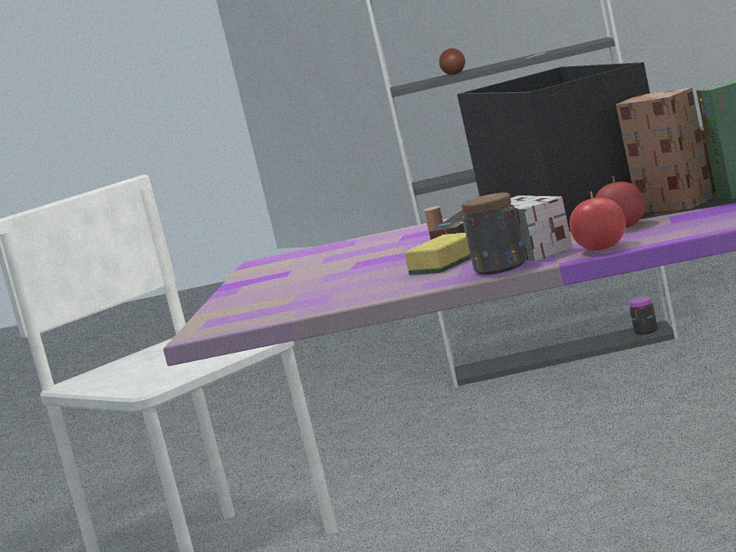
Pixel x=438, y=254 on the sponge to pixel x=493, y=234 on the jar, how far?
0.14 m

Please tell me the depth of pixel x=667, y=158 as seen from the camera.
2.41 m

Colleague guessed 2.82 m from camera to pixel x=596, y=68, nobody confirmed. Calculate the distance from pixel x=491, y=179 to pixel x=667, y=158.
0.36 m

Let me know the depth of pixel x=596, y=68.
2.64 m

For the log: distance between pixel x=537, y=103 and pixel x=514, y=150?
0.13 m

